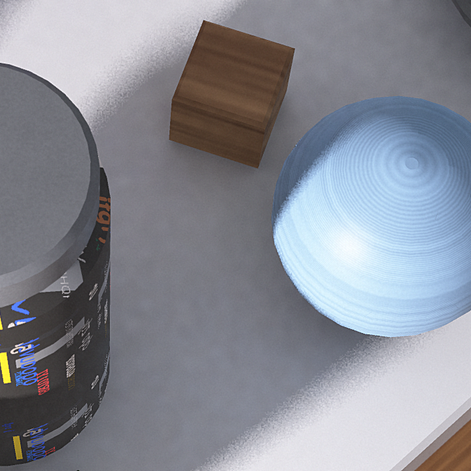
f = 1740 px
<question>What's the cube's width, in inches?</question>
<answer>1.2 in.</answer>
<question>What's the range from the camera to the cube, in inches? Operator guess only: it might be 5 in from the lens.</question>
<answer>19.9 in.</answer>
